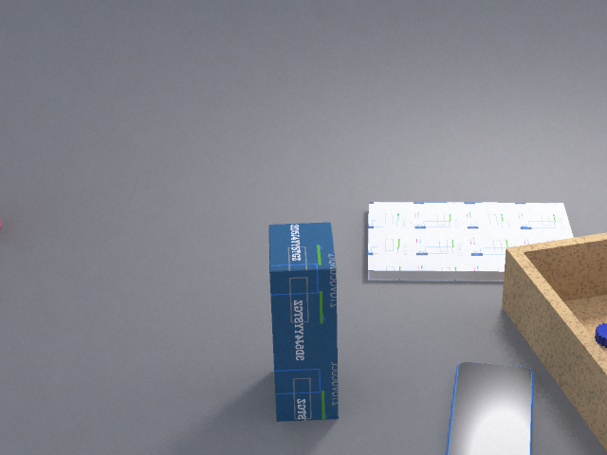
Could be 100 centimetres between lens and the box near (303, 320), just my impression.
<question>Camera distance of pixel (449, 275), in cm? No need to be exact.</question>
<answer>132 centimetres</answer>
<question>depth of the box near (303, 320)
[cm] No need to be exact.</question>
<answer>105 centimetres</answer>
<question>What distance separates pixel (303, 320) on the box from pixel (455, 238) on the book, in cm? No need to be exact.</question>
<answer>38 centimetres</answer>
